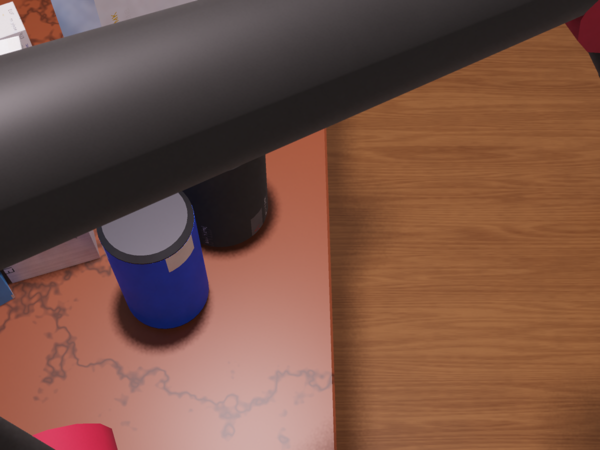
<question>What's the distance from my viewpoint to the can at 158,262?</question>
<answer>543 mm.</answer>
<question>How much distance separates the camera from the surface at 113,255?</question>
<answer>544 mm.</answer>
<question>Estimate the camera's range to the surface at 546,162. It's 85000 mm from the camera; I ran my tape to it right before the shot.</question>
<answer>I think there's been a mix-up: it looks like 1593 mm, not 85000 mm.</answer>
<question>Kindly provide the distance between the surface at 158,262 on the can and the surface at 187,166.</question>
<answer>300 mm.</answer>
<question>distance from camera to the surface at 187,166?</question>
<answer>253 mm.</answer>
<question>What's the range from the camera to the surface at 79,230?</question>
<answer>240 mm.</answer>
